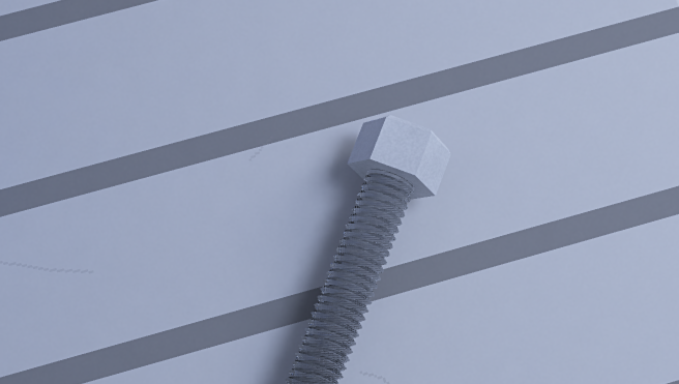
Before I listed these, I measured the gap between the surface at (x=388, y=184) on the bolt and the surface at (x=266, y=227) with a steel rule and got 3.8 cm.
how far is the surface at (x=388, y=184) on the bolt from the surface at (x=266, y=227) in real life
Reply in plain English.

3.8 cm, going by the figure you gave.

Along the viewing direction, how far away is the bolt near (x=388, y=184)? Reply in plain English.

Depth: 37.6 cm.

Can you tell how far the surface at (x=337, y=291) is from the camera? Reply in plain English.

The camera is 36.8 cm from the surface at (x=337, y=291).

